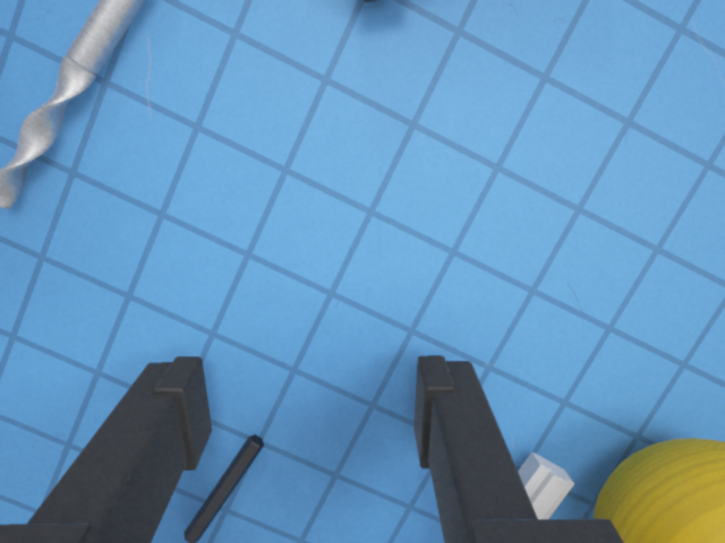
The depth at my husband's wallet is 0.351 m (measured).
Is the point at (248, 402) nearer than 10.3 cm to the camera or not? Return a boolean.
False

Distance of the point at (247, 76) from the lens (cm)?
12.1 cm

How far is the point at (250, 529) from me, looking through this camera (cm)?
14.5 cm

